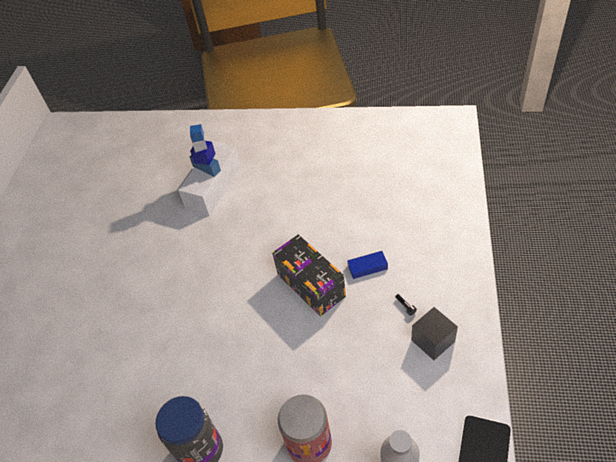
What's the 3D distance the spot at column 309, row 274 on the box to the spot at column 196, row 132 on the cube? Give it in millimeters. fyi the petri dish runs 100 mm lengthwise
377 mm
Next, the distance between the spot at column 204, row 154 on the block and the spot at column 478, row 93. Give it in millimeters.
1527 mm
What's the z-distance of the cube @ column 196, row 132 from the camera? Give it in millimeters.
1224 mm
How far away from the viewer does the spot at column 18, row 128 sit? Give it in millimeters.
1488 mm
